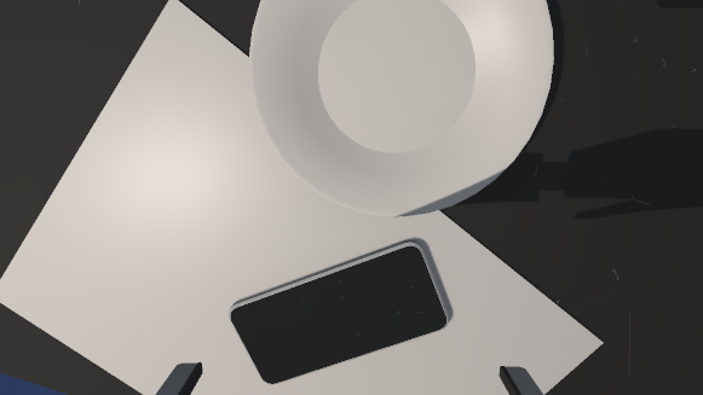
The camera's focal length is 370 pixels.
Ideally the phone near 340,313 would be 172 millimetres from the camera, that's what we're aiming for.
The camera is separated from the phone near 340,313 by 262 millimetres.
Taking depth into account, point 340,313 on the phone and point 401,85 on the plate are 159 millimetres apart.
